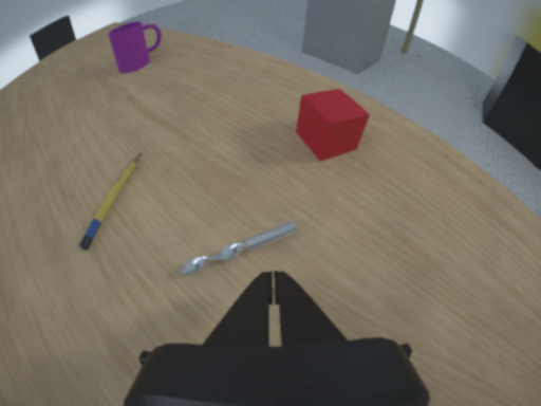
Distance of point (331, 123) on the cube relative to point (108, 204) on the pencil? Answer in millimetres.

That's roughly 235mm.

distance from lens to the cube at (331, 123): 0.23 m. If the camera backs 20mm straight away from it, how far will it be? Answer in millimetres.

That would be 250mm.

